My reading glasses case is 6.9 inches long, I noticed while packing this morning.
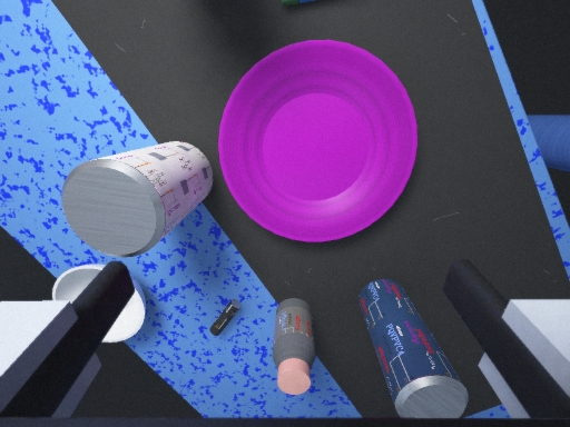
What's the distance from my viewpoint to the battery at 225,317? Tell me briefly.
About 13.1 inches.
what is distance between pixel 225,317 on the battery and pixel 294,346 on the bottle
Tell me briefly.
Around 4 inches, point to point.
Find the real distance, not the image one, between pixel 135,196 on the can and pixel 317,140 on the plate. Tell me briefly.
Close to 6.7 inches.
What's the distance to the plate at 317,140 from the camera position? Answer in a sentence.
Its depth is about 10.7 inches.
